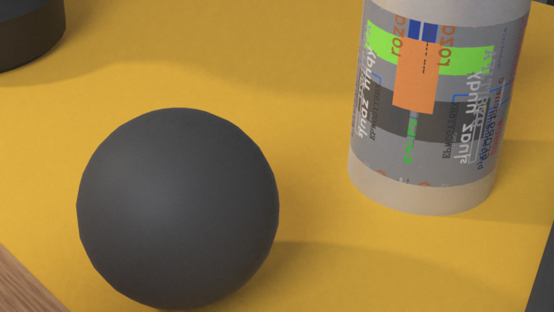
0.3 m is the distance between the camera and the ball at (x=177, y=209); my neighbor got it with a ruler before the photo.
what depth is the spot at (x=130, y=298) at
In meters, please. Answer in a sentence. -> In camera coordinates, the spot at (x=130, y=298) has a depth of 0.326 m.
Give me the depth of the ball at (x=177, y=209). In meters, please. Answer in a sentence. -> Seen from the camera, the ball at (x=177, y=209) lies at a depth of 0.3 m.
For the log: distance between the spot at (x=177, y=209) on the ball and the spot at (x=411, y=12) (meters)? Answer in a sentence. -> As the crow flies, the spot at (x=177, y=209) on the ball to the spot at (x=411, y=12) is 0.138 m.
